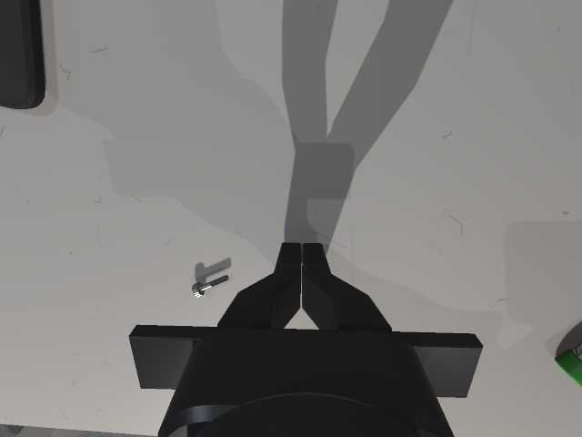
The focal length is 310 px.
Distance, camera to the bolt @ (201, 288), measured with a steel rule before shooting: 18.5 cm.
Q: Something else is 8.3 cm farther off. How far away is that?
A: 26.8 cm.
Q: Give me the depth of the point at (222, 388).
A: 8.1 cm.
